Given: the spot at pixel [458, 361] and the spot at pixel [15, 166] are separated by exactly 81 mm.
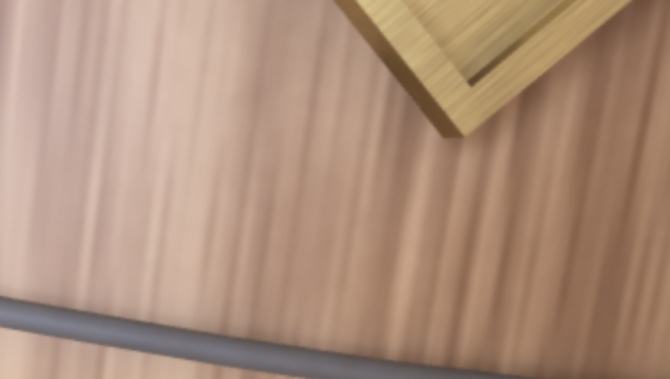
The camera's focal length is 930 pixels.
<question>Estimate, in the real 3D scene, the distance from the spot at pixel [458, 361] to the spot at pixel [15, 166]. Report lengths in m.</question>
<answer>The spot at pixel [458, 361] and the spot at pixel [15, 166] are 0.081 m apart.</answer>
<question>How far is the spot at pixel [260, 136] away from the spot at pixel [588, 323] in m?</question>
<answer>Taking depth into account, the spot at pixel [260, 136] and the spot at pixel [588, 323] are 0.063 m apart.</answer>
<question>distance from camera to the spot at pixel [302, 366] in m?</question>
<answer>In camera coordinates, the spot at pixel [302, 366] has a depth of 0.151 m.</answer>
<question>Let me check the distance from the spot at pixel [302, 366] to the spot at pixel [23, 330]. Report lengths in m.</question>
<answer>The spot at pixel [302, 366] and the spot at pixel [23, 330] are 0.046 m apart.</answer>
